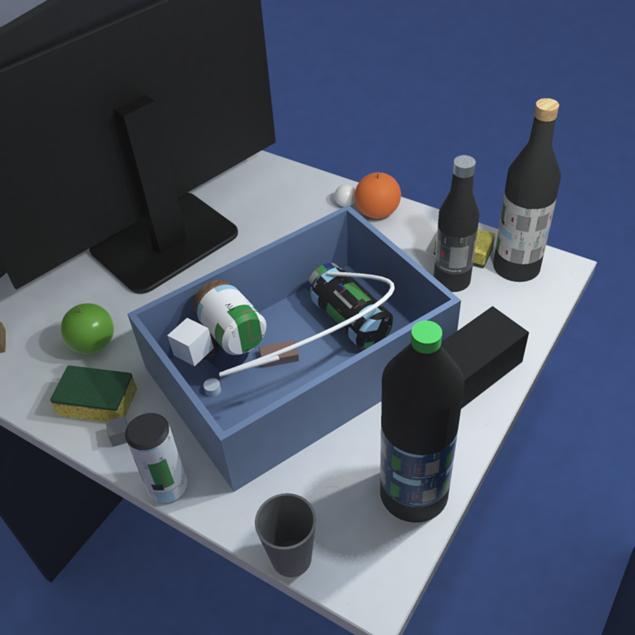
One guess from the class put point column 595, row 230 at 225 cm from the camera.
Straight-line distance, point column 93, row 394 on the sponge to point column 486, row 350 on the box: 55 cm.
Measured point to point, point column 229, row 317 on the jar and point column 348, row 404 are 20 cm apart.
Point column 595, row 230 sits 249 cm from the camera.
